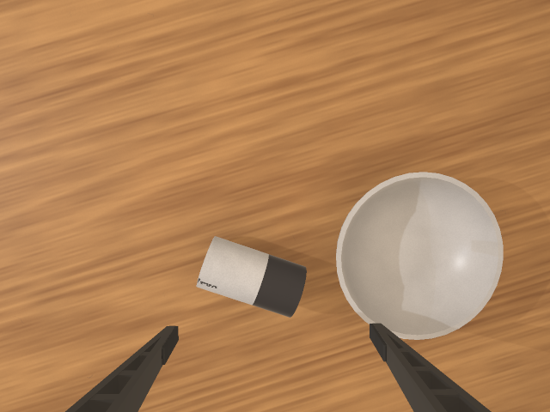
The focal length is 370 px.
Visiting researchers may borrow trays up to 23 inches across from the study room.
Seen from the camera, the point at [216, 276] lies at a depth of 8.3 inches.
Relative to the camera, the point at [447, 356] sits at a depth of 10.1 inches.
